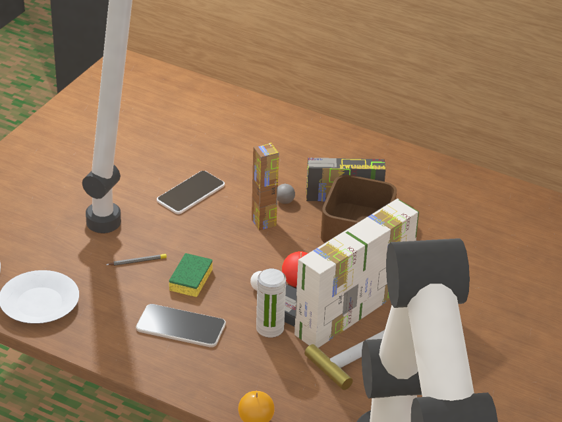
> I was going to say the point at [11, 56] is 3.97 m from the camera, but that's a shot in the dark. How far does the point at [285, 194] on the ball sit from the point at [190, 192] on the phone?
0.21 m.
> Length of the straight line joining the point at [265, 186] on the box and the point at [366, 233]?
0.31 m.
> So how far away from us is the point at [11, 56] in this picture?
4.97 m.
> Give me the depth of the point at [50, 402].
3.72 m.
